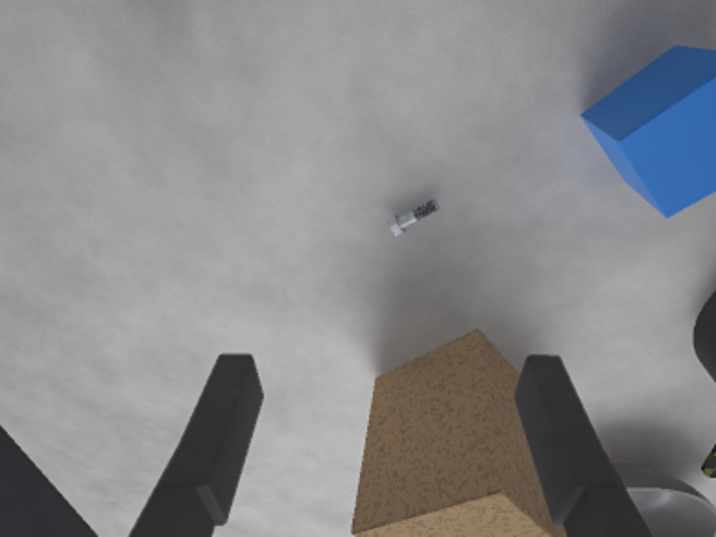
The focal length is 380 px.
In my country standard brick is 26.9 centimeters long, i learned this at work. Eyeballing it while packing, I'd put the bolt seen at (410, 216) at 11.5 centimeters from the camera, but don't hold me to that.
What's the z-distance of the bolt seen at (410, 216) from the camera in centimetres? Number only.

17.7

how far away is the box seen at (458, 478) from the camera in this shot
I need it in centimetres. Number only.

16.4

